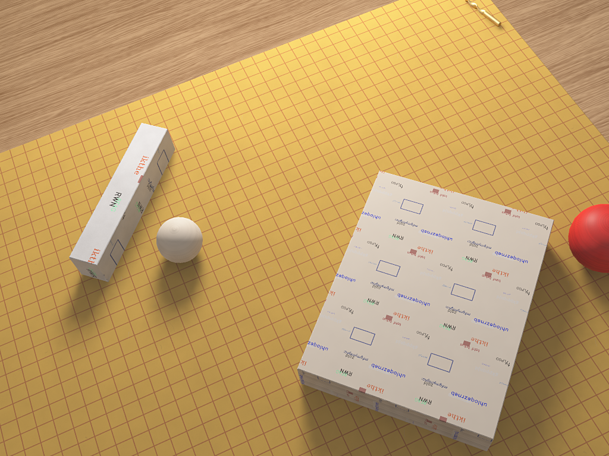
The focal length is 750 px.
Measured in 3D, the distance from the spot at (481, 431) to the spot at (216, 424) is 276 millimeters.
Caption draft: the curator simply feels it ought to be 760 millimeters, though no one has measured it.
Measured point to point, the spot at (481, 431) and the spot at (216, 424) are 276 millimeters apart.
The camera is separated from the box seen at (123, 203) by 899 millimeters.
